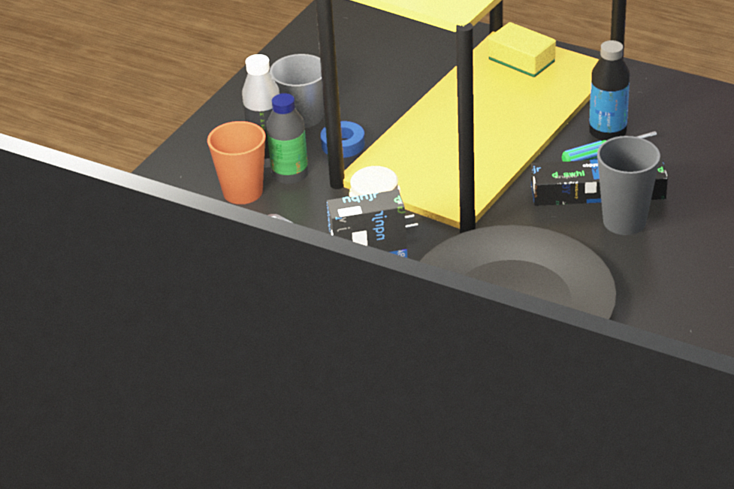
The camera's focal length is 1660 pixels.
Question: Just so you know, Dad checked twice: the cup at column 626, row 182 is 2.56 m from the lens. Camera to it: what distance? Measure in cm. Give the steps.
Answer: Distance = 256.0 cm (from the question)
There's nothing to calculate: the depth is 256.0 cm.
